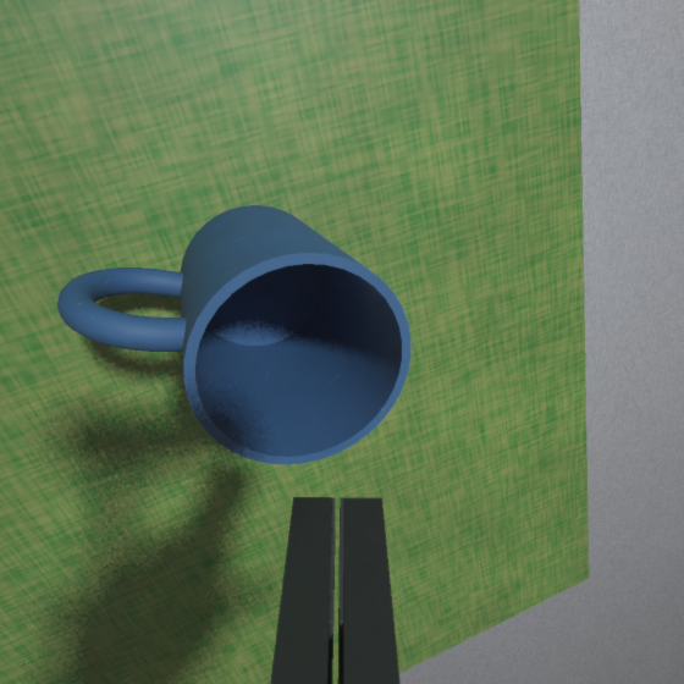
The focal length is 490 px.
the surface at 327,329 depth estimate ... 214 millimeters
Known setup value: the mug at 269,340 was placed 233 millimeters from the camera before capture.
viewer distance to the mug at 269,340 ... 233 millimeters
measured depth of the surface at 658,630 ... 2093 millimeters
